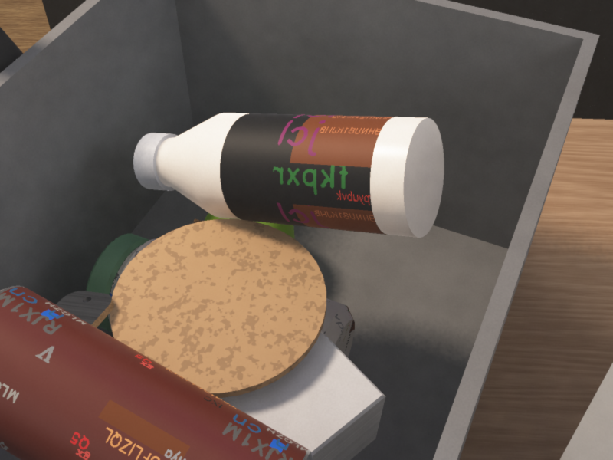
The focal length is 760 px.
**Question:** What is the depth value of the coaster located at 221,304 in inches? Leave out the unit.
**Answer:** 13.5

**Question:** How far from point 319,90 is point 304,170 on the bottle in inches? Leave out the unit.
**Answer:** 6.4

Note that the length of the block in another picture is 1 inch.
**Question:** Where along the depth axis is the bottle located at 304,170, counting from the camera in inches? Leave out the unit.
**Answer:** 13.2

